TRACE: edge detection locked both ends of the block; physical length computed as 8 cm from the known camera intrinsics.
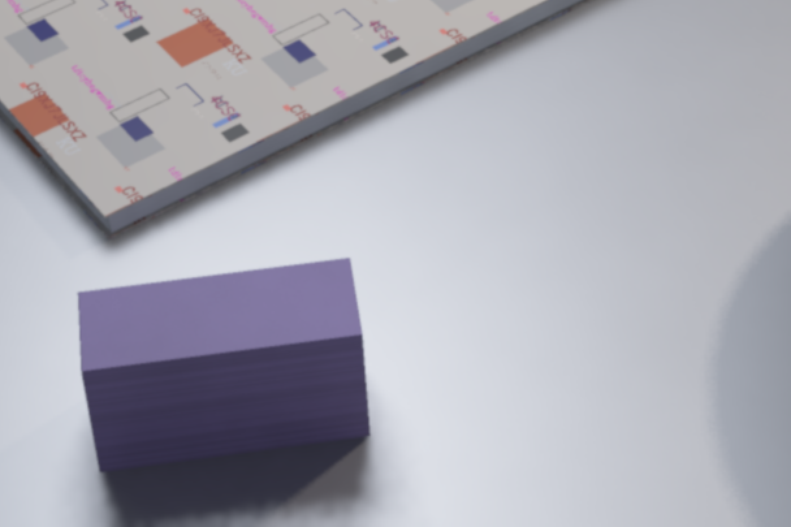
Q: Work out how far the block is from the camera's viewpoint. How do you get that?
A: Physical size = 8.0 cm, as given
Opposite edges: (83, 383), (363, 345)
Size in the image = √((363 - 83)² + (383 - 345)²) = 283 px
Focal length ≈ 2470 px
Distance = focal length × physical size / size in the image = 2470 × 8.0 / 283 = 69.8 cm
